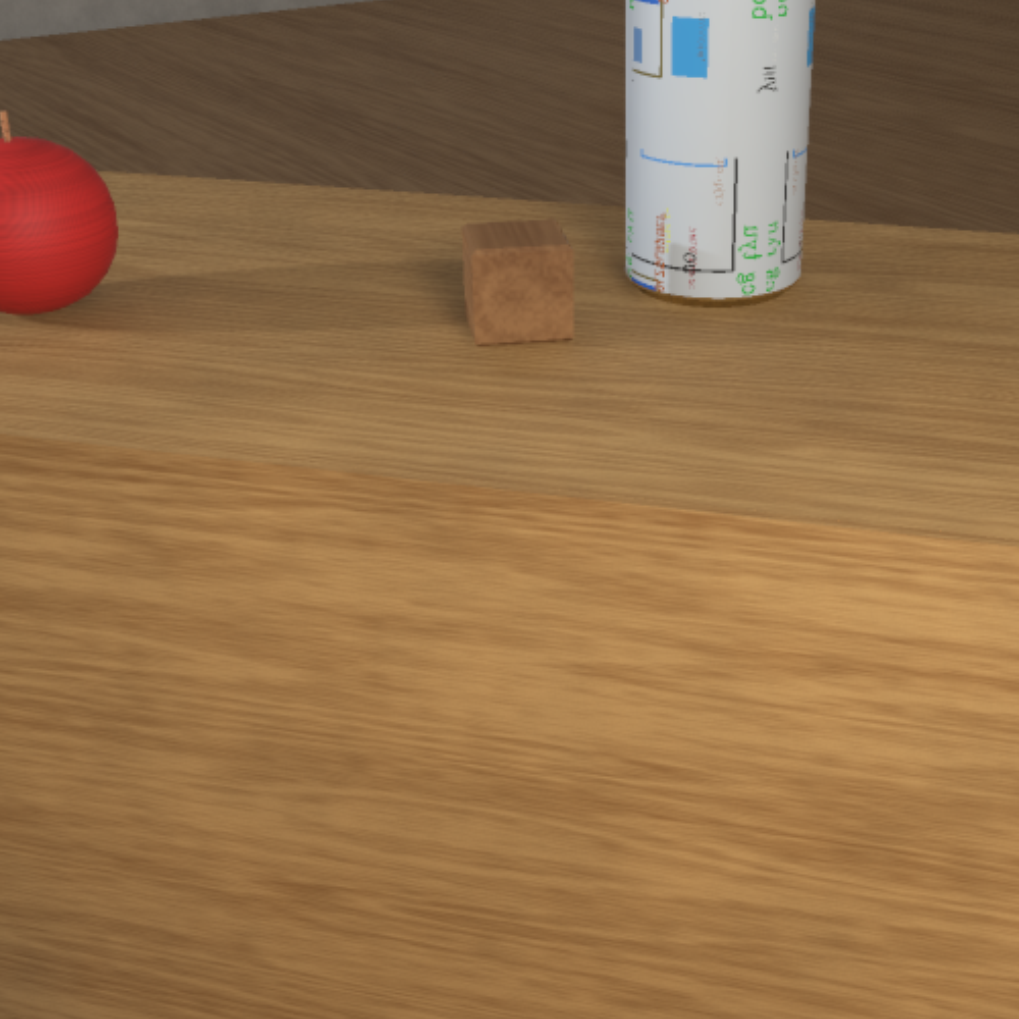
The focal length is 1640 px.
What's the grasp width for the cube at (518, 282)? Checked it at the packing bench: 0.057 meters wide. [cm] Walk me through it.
Real size ≈ 5.7 cm (given)
Answer: 5.7 cm
